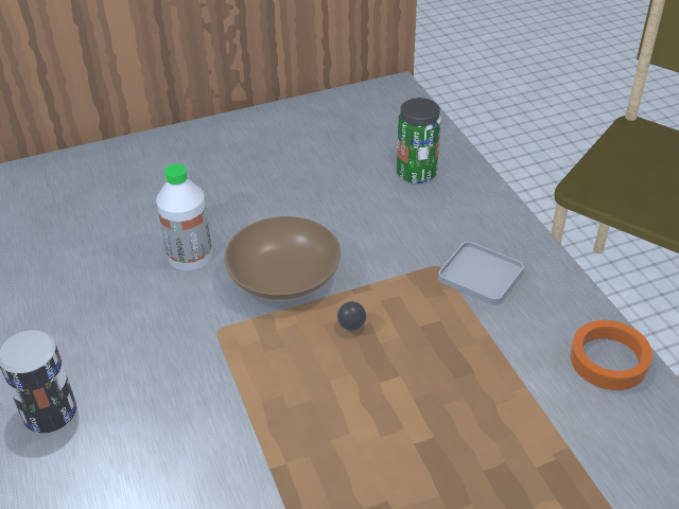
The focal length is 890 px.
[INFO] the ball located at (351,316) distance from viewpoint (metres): 1.177
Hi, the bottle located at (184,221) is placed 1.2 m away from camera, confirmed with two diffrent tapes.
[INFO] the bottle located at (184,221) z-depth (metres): 1.2
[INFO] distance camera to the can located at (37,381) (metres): 0.992
